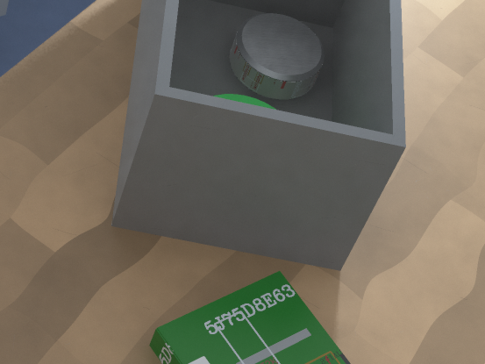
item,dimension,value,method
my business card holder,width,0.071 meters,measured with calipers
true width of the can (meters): 0.08
